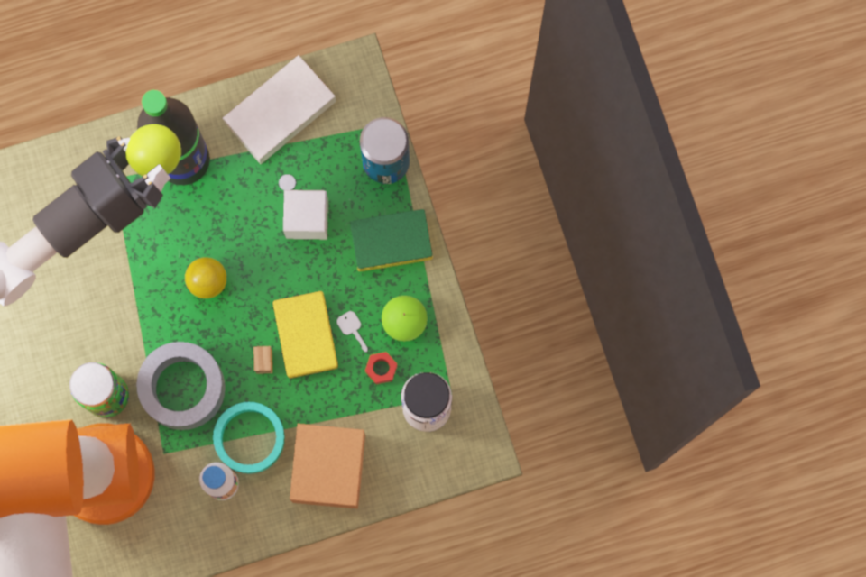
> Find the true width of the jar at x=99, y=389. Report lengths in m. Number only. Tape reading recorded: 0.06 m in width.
0.06
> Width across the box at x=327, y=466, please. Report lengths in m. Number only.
0.09
